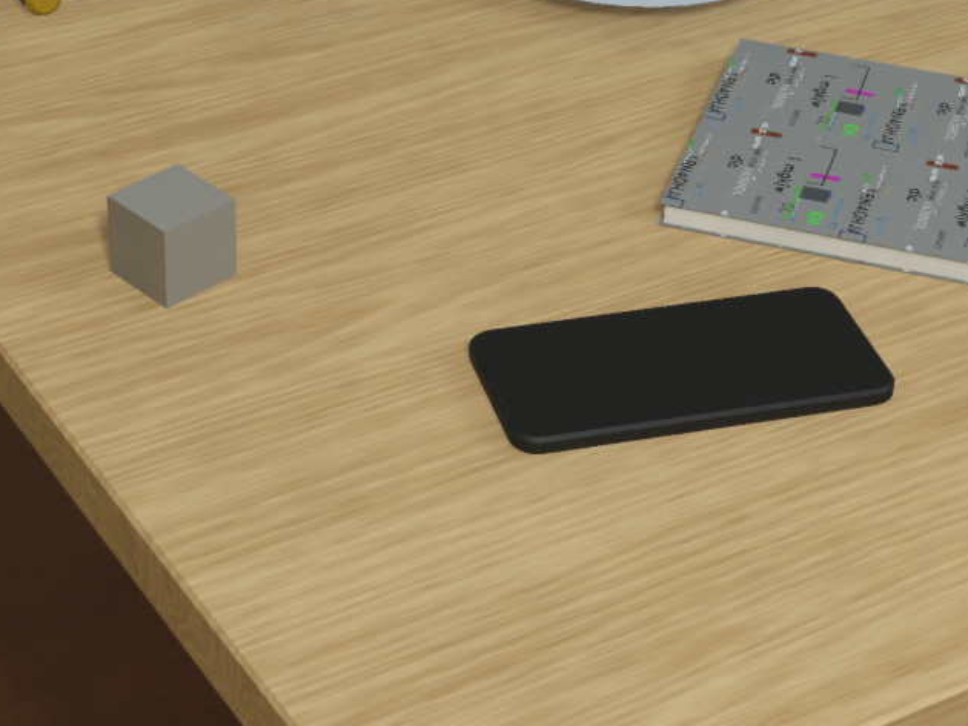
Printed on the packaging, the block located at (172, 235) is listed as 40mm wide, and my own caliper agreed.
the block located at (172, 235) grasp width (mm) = 40
